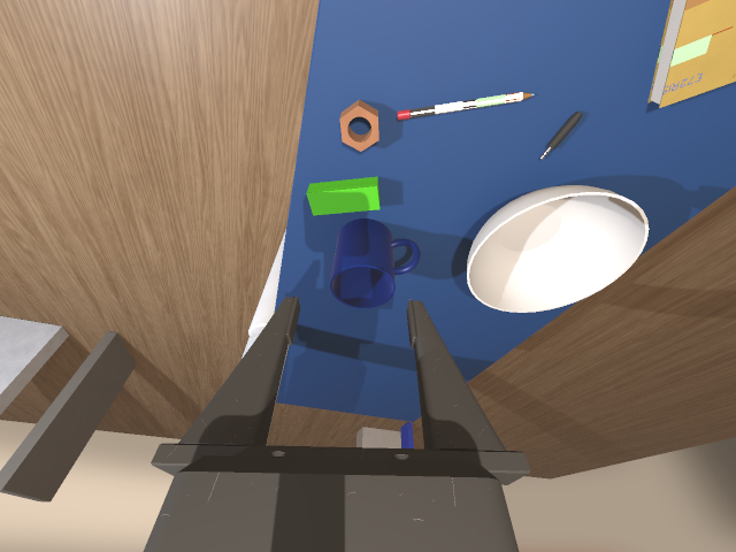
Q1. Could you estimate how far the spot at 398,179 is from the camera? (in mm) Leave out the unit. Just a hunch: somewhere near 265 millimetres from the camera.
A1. 354

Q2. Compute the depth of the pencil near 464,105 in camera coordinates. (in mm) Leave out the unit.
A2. 287

